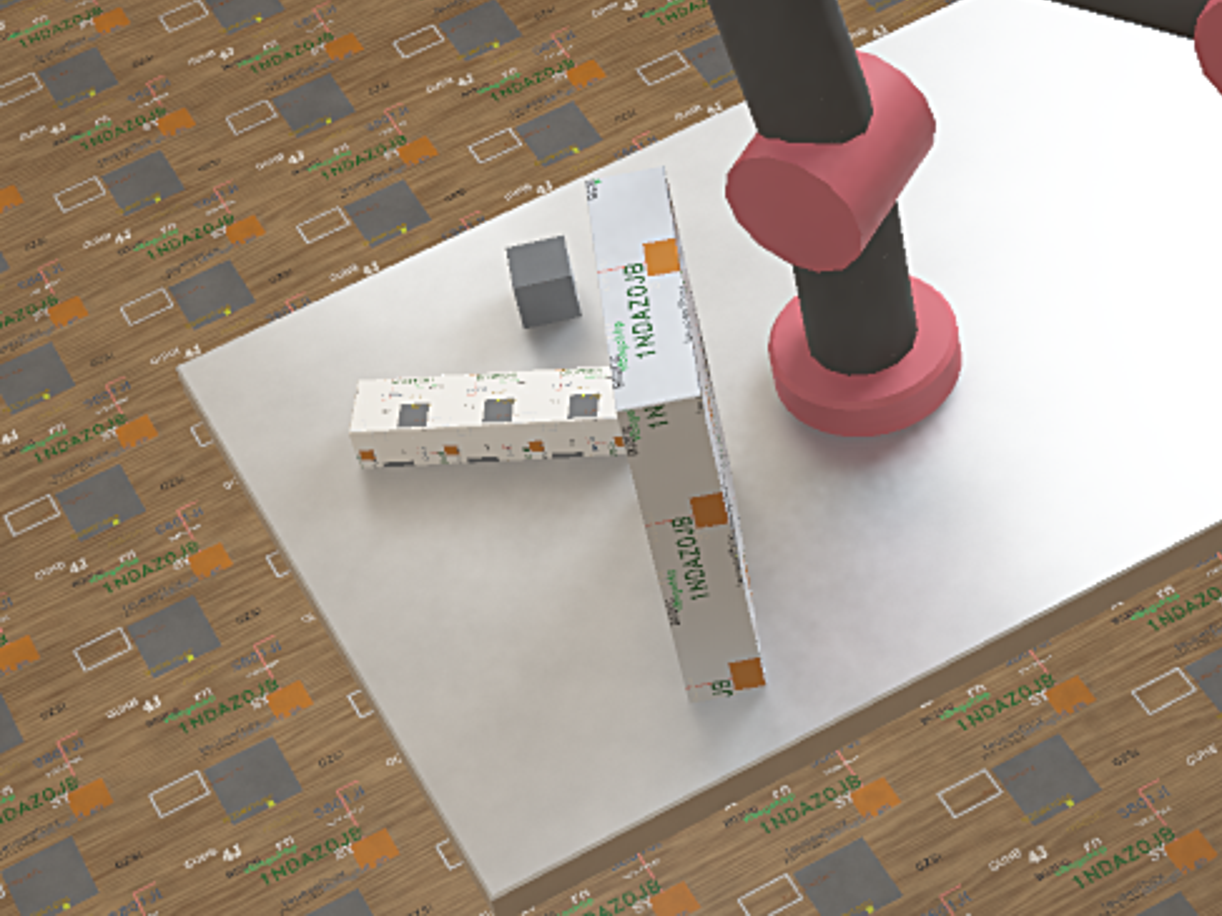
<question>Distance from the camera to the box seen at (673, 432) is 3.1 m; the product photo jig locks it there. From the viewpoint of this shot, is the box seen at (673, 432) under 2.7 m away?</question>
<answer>no</answer>
